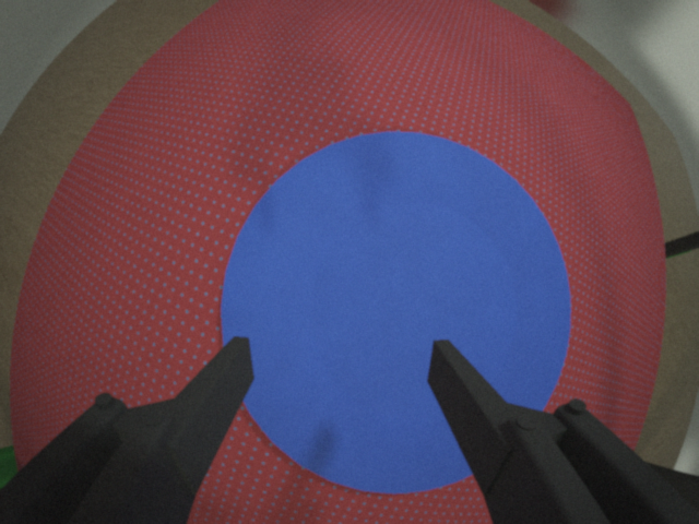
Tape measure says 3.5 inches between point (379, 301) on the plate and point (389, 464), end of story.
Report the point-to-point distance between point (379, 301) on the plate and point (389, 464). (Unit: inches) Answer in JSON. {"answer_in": 3.5}
